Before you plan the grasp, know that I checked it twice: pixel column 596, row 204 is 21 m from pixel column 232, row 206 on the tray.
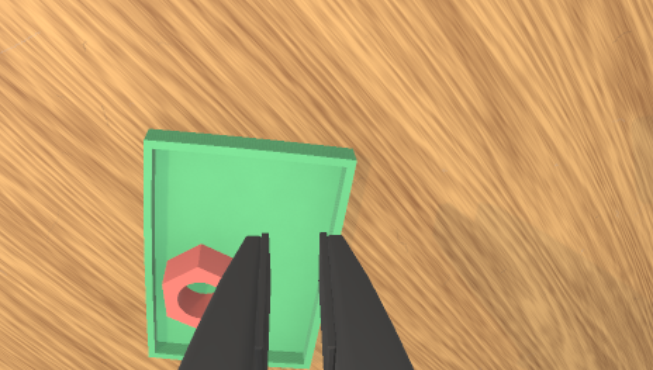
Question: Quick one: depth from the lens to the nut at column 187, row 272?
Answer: 25.9 centimeters, roughly.

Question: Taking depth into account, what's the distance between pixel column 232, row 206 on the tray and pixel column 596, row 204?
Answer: It looks closer to 20.8 centimeters, so I'd double-check that 21 m.

